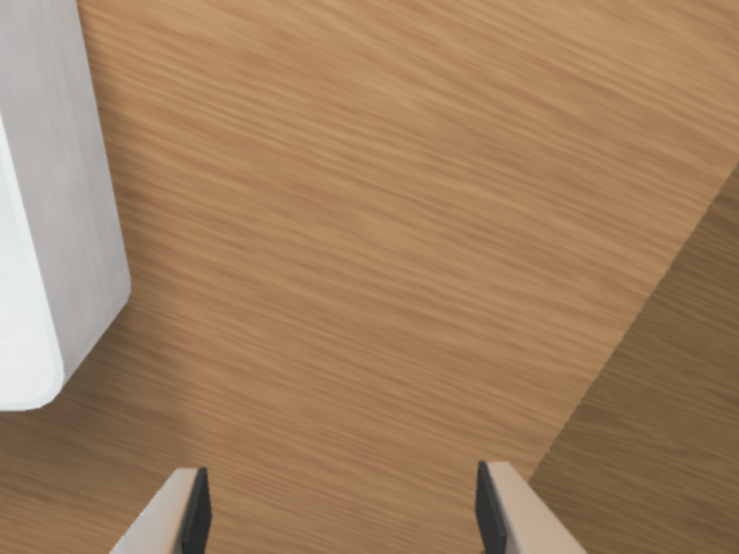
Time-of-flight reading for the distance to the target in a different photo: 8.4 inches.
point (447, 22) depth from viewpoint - 12.7 inches
